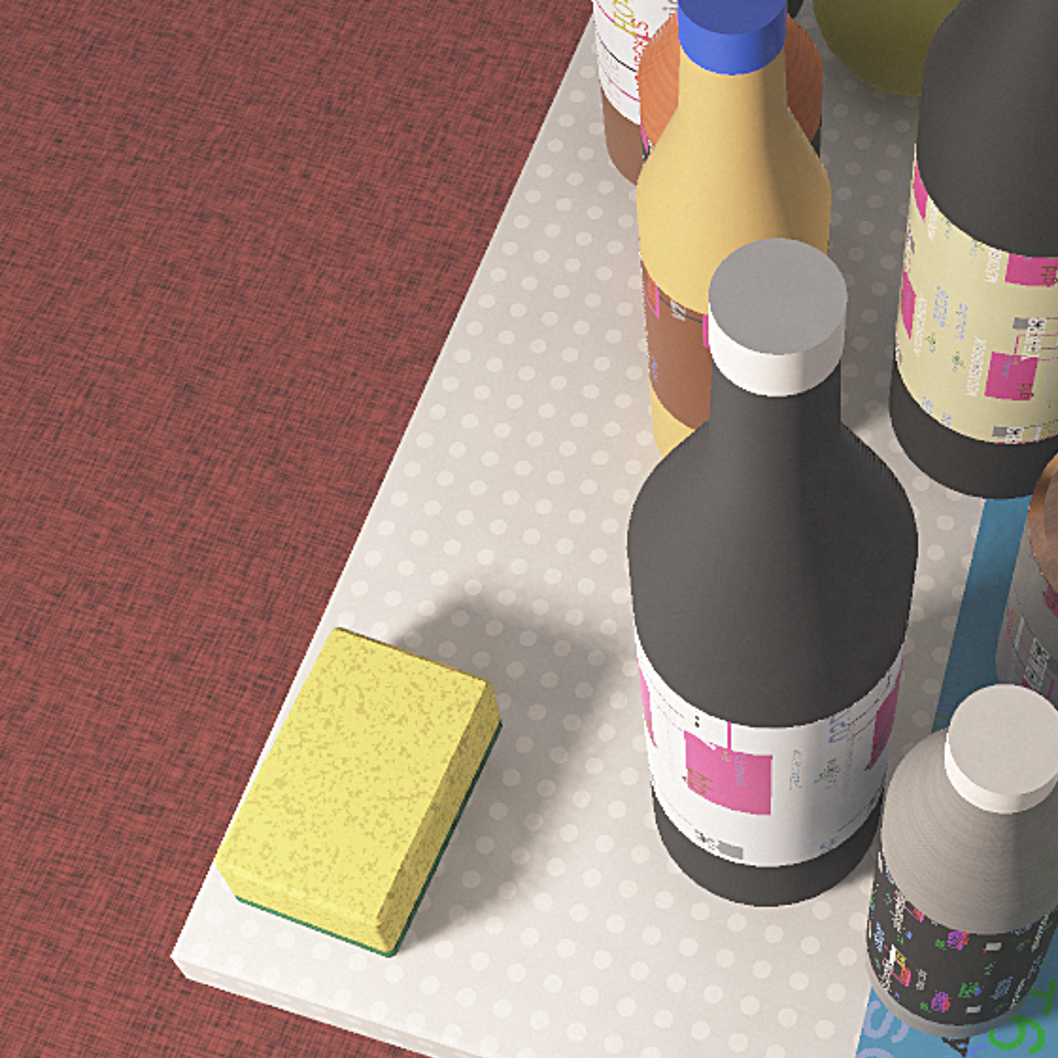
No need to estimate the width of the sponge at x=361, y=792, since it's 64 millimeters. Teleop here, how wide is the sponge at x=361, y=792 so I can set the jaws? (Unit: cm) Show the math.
Physical size: about 6.4 cm, as given
Answer: 6.4 cm
